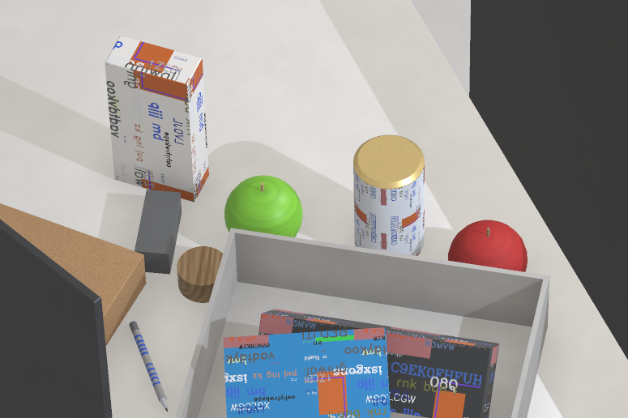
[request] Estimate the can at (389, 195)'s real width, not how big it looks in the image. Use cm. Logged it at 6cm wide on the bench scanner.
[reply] 6cm
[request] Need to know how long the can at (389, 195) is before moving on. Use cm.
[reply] 10cm
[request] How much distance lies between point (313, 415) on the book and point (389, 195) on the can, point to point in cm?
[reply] 23cm
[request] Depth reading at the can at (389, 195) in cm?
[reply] 357cm
